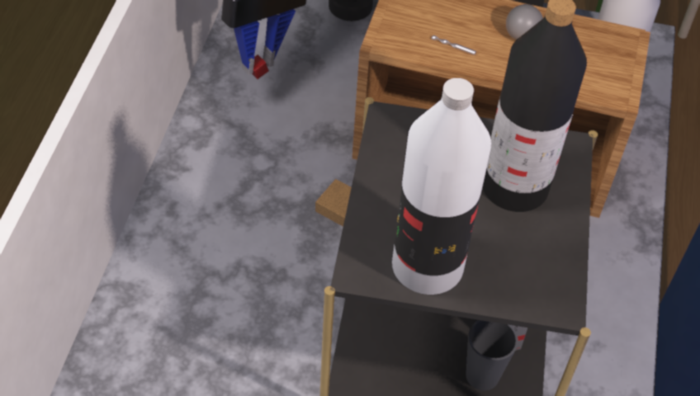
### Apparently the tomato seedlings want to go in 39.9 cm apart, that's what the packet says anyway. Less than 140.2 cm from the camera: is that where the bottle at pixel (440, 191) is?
yes

